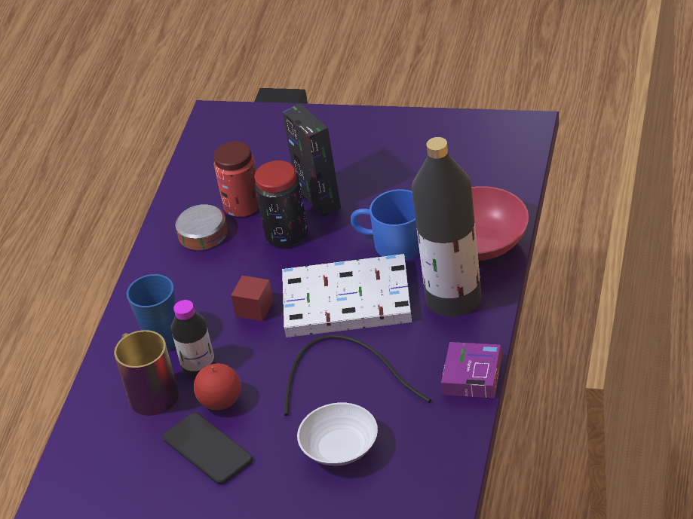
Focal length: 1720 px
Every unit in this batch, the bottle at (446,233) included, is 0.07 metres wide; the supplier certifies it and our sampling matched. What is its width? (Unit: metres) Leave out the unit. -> 0.07
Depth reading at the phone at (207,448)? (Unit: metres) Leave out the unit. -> 2.09
